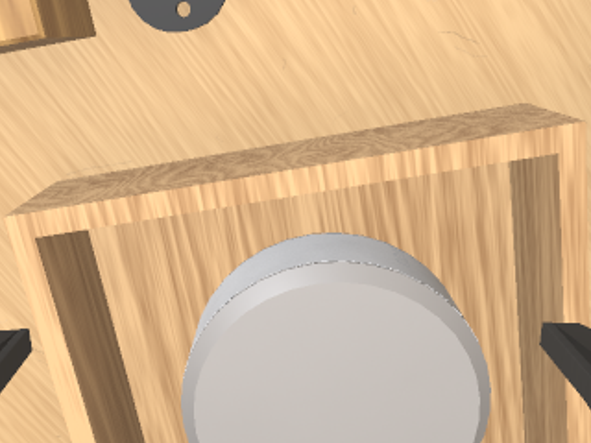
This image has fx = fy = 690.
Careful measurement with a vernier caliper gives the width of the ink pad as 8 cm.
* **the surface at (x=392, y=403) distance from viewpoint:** 18.1 cm
